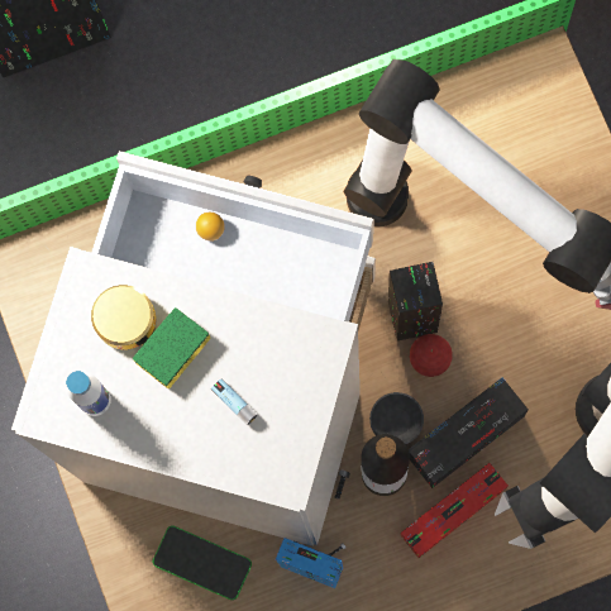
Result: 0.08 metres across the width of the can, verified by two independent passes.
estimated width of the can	0.08 metres
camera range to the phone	2.51 metres
